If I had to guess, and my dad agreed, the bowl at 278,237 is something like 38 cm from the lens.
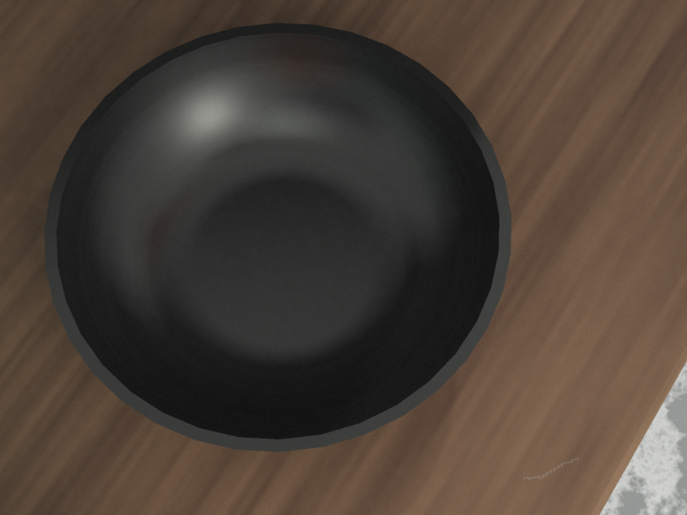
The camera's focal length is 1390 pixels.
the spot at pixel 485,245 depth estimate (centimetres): 34.7
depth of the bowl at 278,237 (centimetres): 36.9
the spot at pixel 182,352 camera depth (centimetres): 35.5
